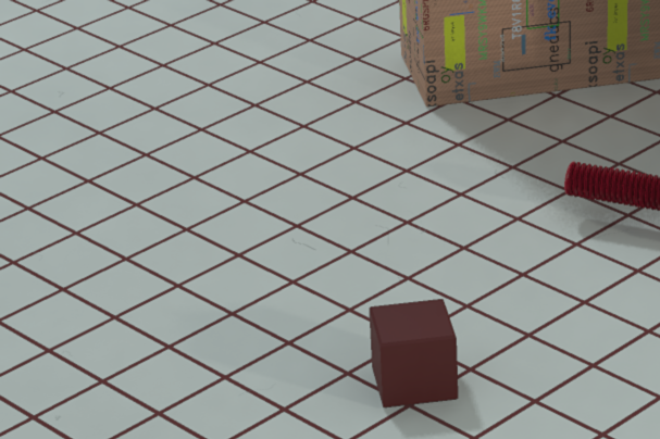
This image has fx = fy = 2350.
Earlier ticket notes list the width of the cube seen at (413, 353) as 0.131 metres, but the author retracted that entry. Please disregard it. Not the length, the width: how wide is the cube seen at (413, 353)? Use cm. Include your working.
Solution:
Distance ~ 91.9 cm
Opposite edges: (372, 357), (456, 348)
Size in pixels = sqrt((456 - 372)**2 + (357 - 348)**2) = 84 px
Physical size = distance * size in pixels / focal length = 91.9 * 84 / 2350 = 3.3 cm
